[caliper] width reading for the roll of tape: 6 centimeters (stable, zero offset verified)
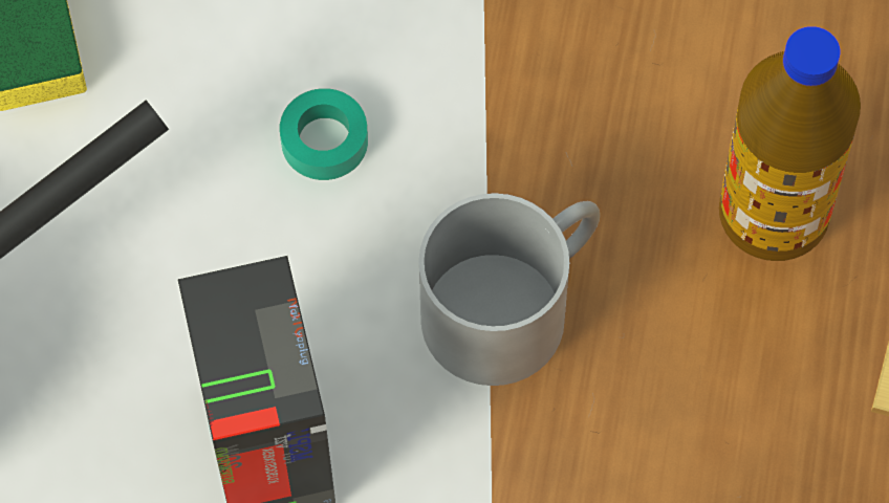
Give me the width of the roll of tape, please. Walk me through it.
Physical span = 6.0 cm (as stated)
So the width is 6.0 cm.
